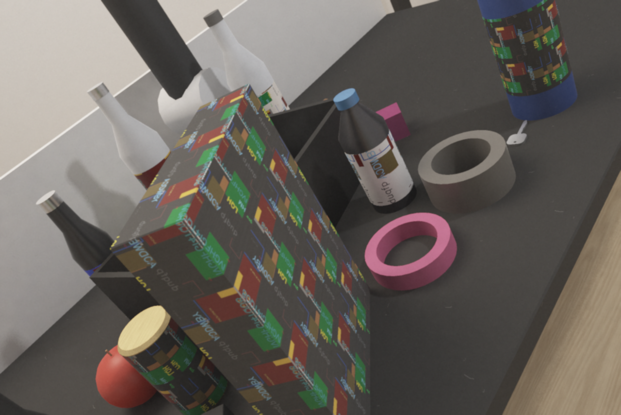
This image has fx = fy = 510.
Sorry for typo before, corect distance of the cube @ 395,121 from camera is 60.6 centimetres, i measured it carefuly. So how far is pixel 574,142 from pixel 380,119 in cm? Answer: 17.6
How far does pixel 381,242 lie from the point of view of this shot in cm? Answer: 45.5
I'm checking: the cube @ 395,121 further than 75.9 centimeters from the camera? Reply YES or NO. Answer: NO
